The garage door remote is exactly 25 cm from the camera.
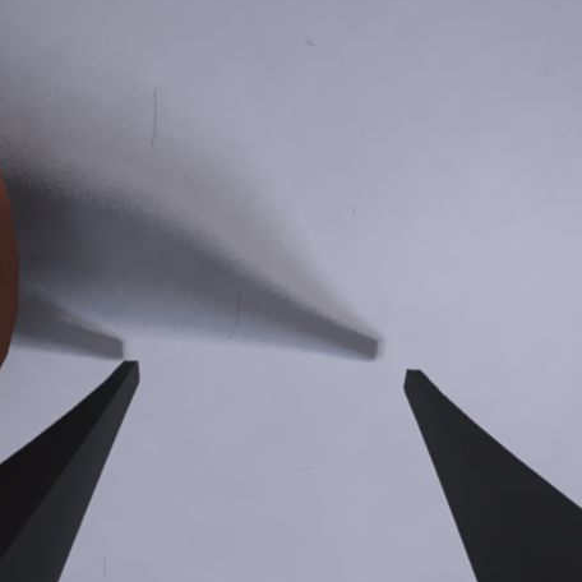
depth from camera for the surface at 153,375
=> The depth at the surface at 153,375 is 12.9 cm.
